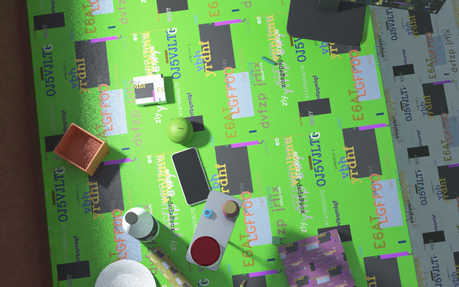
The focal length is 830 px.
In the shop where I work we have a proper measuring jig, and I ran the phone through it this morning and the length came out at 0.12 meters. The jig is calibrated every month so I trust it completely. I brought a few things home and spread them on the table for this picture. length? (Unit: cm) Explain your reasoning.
Physical size ≈ 12.0 cm (from the question)
No estimate is needed, so the answer is 12.0 cm.
